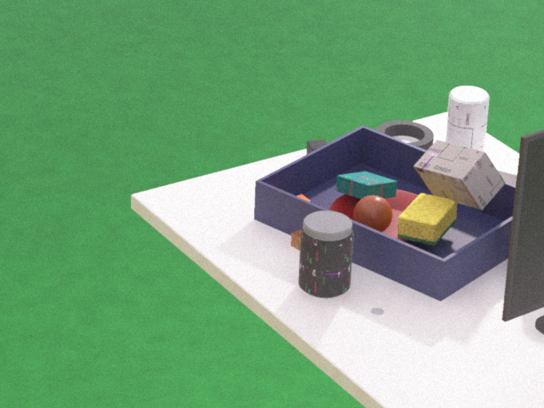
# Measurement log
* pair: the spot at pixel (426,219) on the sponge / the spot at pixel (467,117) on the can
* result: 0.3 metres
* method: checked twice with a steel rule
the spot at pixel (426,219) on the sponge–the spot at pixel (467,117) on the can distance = 0.3 metres
